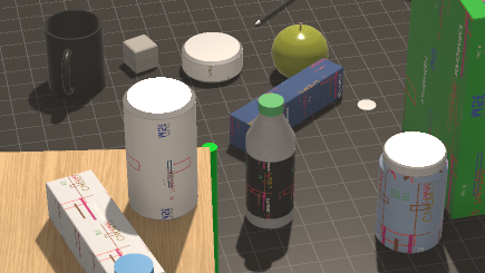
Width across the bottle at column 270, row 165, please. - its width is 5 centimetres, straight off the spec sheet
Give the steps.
Physical size = 5.0 cm, as given
No estimate is needed, so the answer is 5.0 cm.
